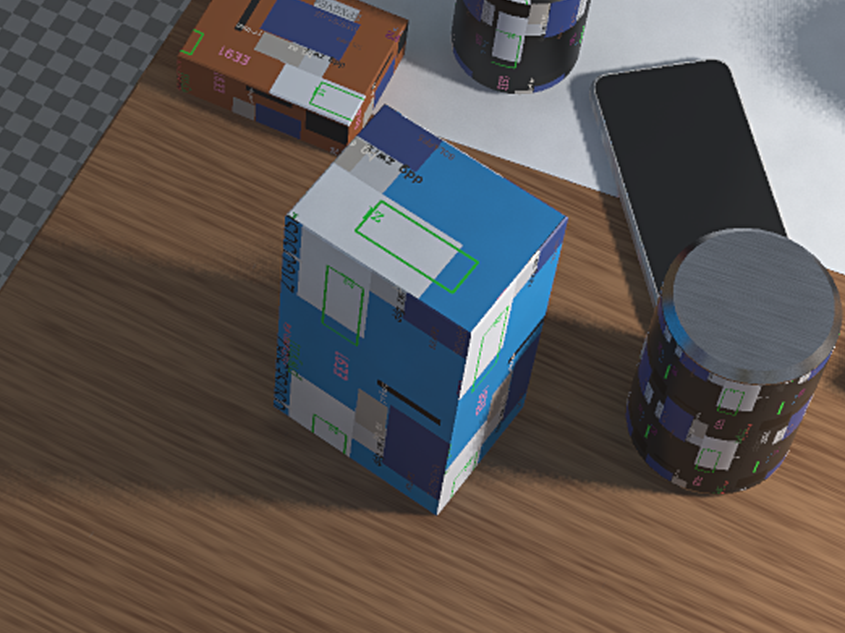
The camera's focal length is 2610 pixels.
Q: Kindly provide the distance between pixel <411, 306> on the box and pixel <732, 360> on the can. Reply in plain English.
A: About 5.5 in apart.
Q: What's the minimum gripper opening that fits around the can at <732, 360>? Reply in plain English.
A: That'd be about 2.8 in.
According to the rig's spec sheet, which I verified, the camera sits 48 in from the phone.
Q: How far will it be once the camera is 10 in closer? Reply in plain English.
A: That comes to 38 in.
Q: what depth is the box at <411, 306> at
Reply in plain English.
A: Depth: 39.7 in.
